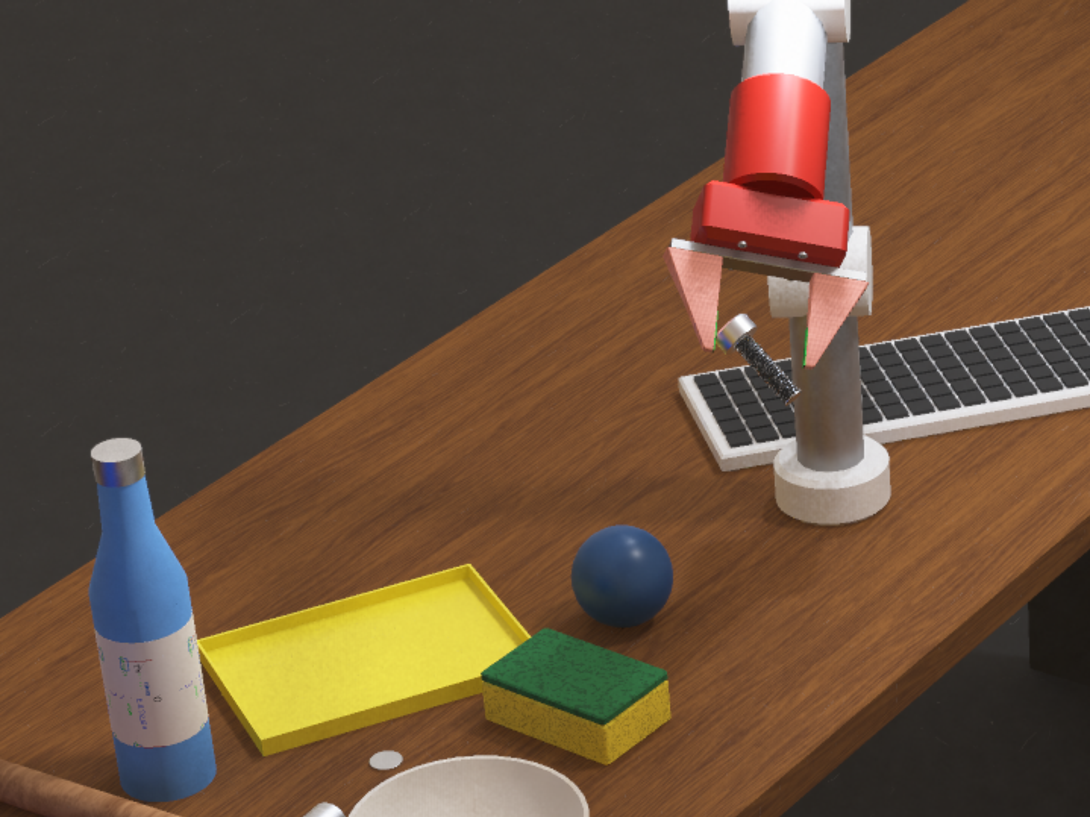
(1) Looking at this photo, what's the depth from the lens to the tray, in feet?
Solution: about 7.9 feet
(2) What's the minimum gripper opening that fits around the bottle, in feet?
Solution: about 0.2 feet
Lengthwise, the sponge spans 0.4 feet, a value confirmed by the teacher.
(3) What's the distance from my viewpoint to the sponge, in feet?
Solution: about 8.2 feet
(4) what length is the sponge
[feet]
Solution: 0.4 feet
